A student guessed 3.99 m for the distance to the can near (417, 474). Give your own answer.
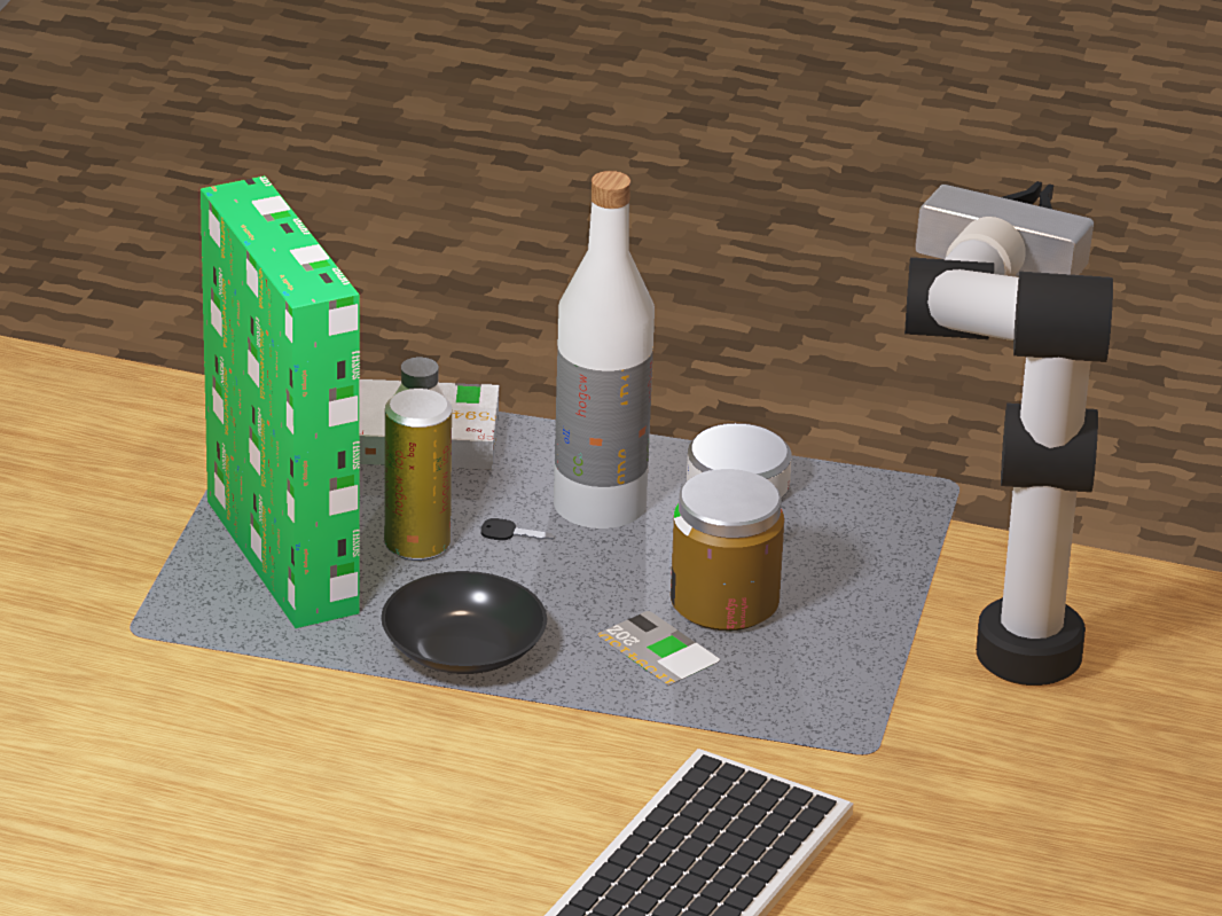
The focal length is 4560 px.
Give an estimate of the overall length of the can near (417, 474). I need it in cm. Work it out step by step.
Depth: about 361.3 cm
Endpoints: (417, 389), (417, 560)
Size in the image = 560 - 389 = 171 px
Actual size = depth * size in the image / focal length = 361.3 * 171 / 4560 = 13.5 cm
